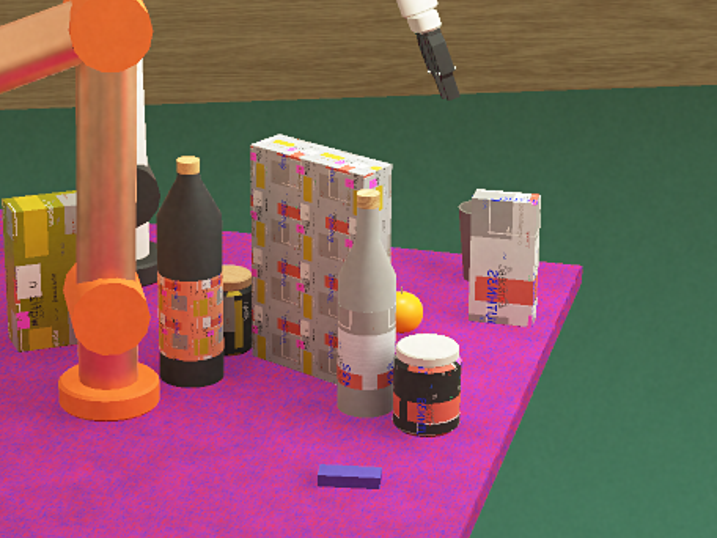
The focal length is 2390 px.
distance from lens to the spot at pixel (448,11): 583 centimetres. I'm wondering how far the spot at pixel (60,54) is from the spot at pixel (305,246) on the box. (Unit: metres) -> The distance from the spot at pixel (305,246) on the box to the spot at pixel (60,54) is 0.39 meters.
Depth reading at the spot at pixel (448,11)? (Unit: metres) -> The depth of the spot at pixel (448,11) is 5.83 meters.
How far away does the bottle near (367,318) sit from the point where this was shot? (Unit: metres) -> In camera coordinates, the bottle near (367,318) has a depth of 2.64 meters.
